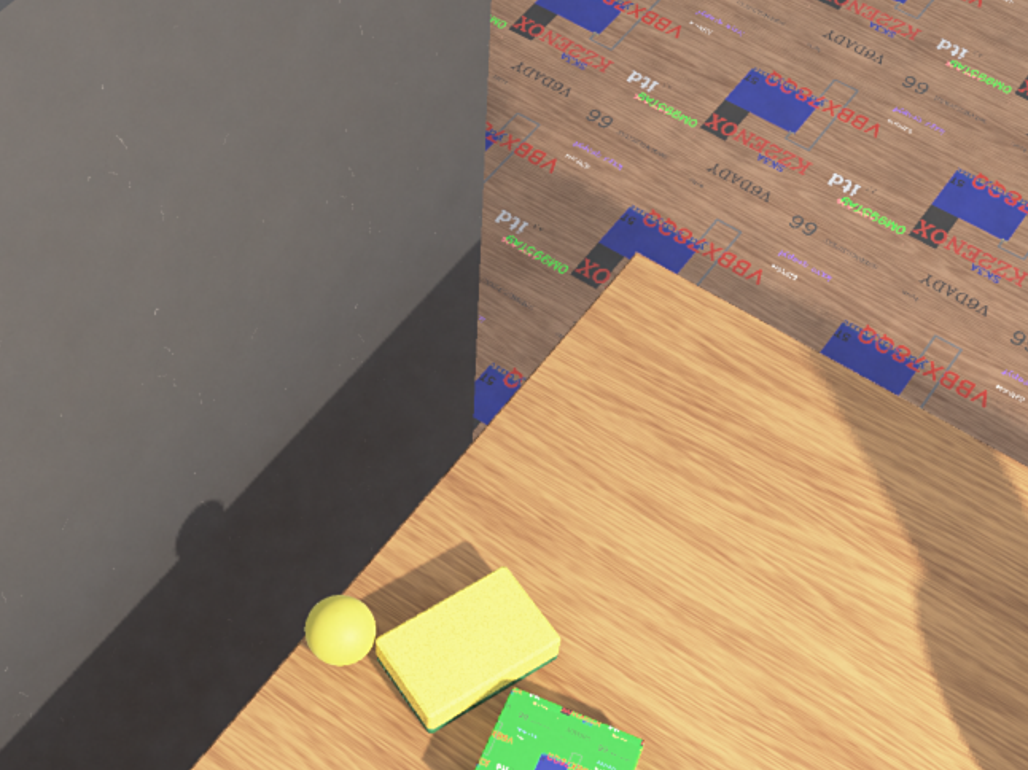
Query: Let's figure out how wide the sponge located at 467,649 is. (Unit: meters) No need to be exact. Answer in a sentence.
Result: I'd say 0.07 metres.
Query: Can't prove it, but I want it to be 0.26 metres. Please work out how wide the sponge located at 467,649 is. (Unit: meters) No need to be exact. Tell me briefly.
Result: Something like 0.07 metres.
